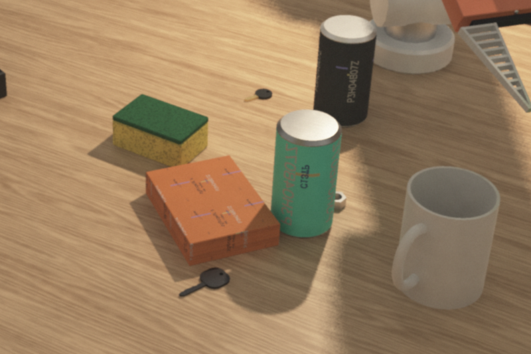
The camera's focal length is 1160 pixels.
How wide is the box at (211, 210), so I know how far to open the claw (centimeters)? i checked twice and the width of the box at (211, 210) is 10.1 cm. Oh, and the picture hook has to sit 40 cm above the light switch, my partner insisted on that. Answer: 10.1
